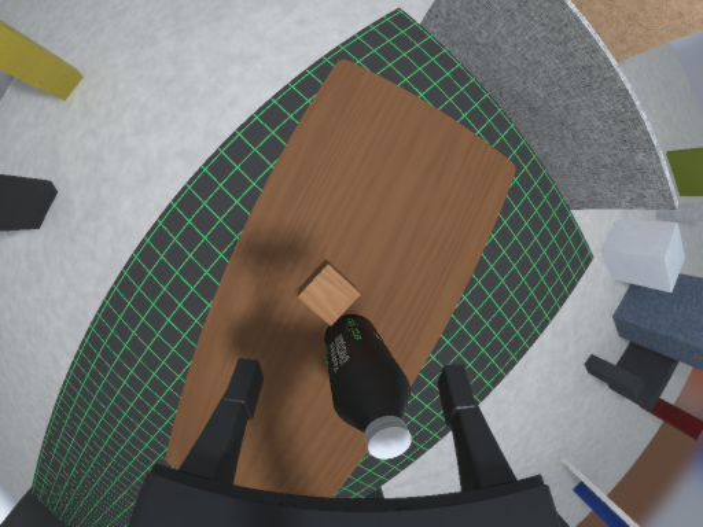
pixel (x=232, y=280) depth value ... 0.34 metres.
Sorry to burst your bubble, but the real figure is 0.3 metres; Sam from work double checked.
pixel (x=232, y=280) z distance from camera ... 0.3 metres.
